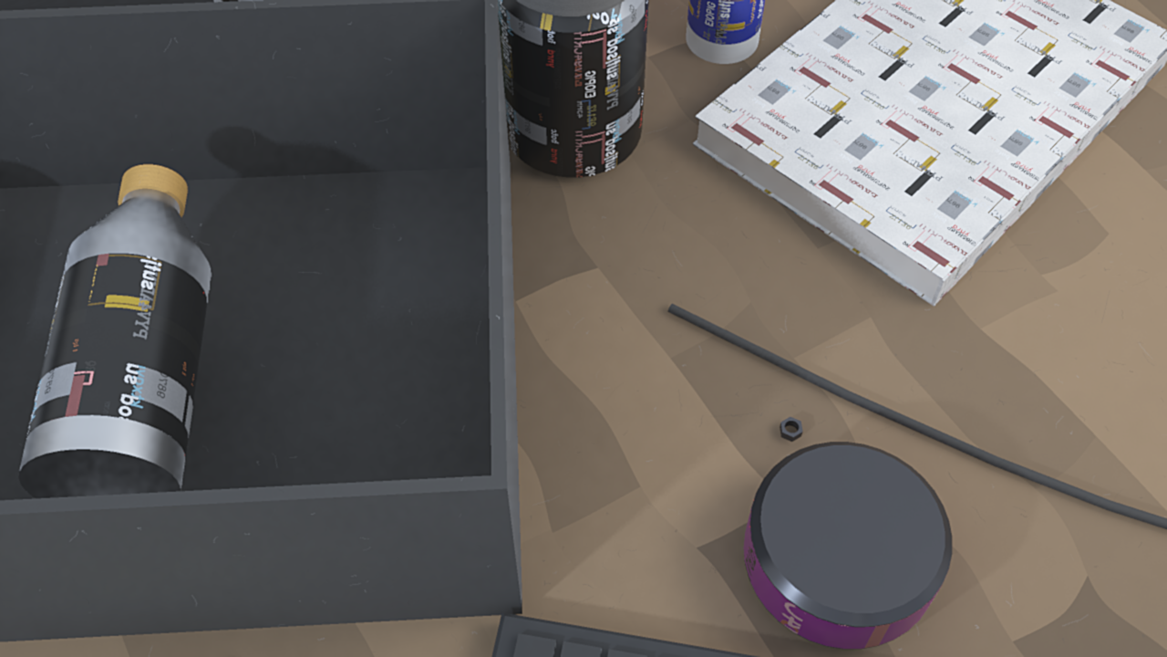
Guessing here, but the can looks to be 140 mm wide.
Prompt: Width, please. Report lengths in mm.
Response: 82

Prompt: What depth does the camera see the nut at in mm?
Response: 583

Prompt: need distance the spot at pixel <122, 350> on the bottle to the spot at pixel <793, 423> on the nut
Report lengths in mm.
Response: 301

